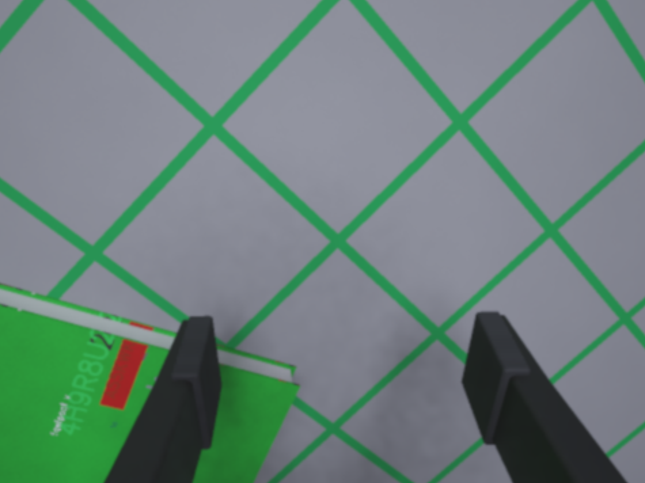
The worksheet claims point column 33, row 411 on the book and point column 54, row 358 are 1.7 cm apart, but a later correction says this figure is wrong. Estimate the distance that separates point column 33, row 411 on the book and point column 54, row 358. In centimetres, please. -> 2.2 cm
